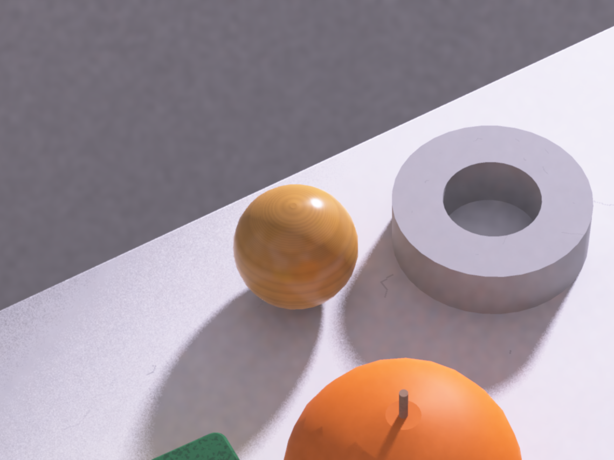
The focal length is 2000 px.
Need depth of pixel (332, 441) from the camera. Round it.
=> Pixel (332, 441) has a depth from the camera of 54 centimetres.
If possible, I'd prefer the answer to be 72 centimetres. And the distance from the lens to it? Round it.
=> Relative to the camera, pixel (332, 441) sits at a depth of 54 centimetres.
